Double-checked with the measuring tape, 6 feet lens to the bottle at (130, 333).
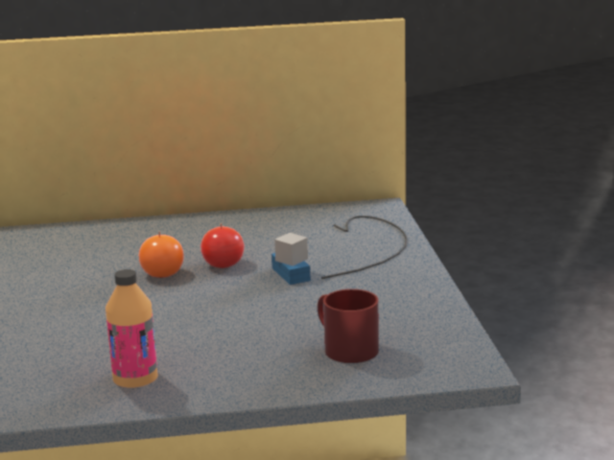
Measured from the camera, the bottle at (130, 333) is 6 feet away.
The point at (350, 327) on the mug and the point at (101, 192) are 3 feet apart.
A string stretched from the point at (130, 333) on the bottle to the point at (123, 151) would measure 3 feet.
